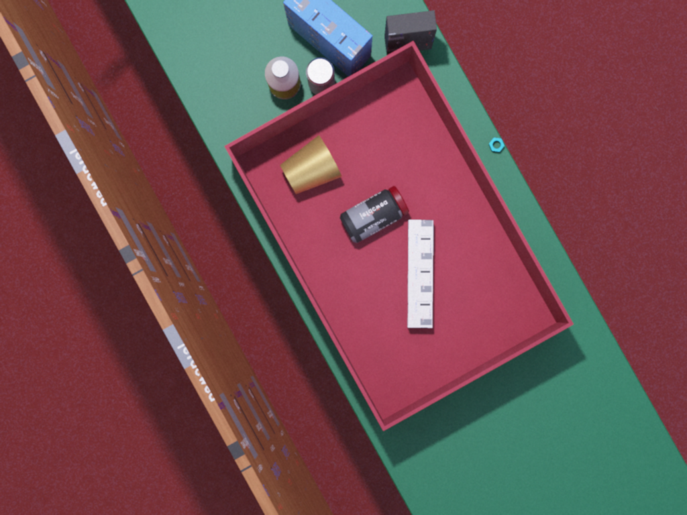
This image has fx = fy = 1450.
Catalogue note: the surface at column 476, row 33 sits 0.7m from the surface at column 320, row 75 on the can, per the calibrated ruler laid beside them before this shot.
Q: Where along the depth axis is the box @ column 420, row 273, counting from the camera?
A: approx. 2.07m
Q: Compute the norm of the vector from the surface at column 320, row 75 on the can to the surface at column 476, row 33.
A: 0.7m
